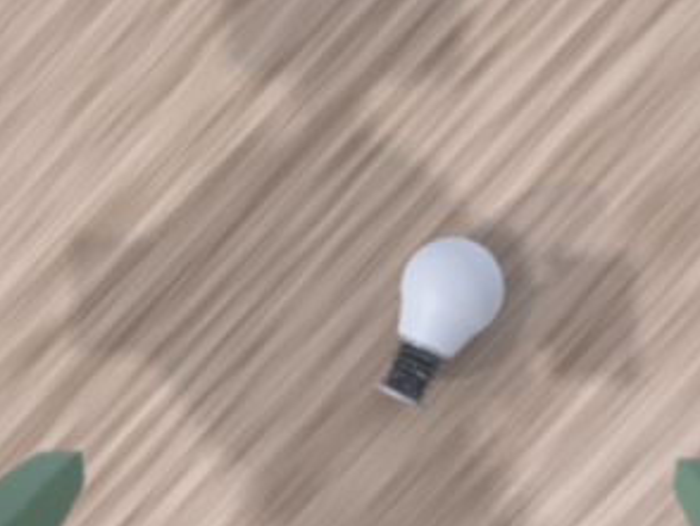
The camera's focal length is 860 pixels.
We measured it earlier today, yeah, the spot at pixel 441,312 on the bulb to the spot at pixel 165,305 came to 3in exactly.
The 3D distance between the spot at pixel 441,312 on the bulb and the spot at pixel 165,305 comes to 3in.
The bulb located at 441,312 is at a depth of 8in.
